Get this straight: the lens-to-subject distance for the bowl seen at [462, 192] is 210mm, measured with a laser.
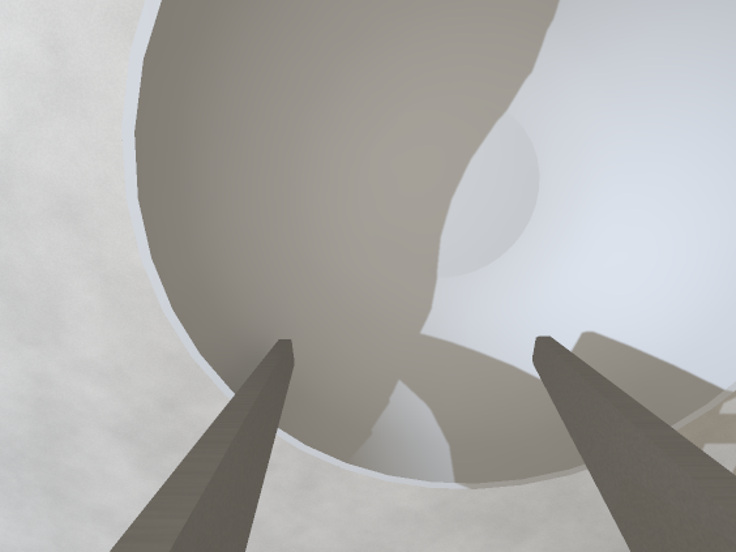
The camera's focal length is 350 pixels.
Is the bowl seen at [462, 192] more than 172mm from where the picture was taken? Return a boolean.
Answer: true
